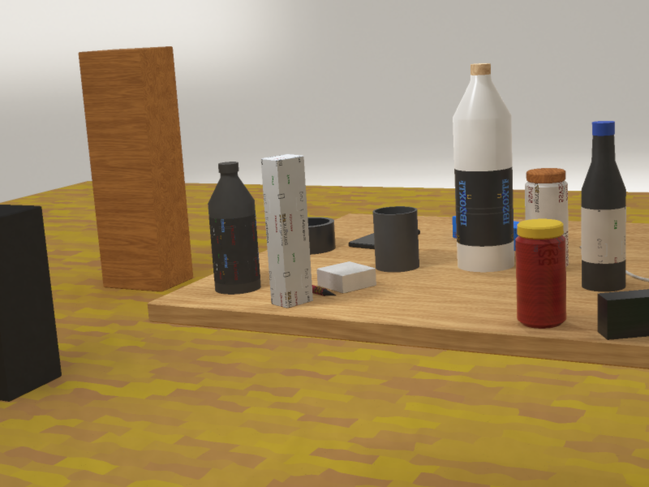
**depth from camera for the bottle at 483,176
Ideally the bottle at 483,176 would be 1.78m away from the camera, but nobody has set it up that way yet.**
Estimated at 1.53m.

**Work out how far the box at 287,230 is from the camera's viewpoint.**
The box at 287,230 sits about 1.41m away.

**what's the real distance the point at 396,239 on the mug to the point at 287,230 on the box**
I get 0.24m.

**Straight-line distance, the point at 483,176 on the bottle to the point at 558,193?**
Roughly 0.11m.

